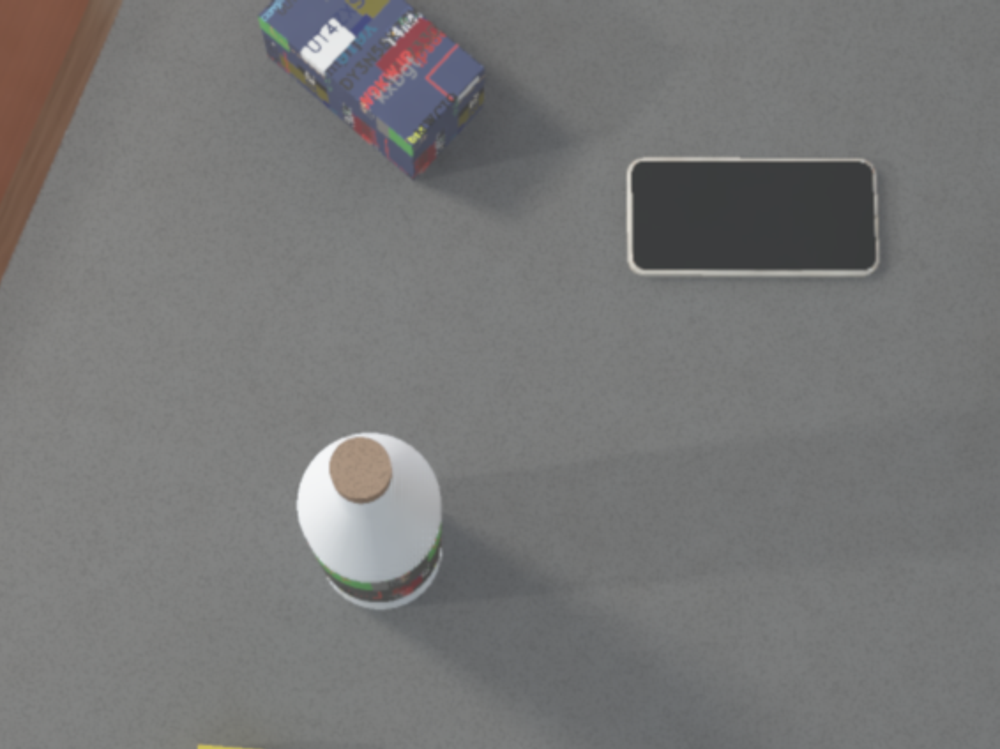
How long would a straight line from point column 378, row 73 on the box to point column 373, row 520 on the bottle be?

roughly 13.5 inches

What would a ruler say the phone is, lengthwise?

roughly 6.3 inches

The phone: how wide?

roughly 3 inches

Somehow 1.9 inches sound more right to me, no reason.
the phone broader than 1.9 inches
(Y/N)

Y

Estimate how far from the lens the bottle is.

roughly 39.5 inches

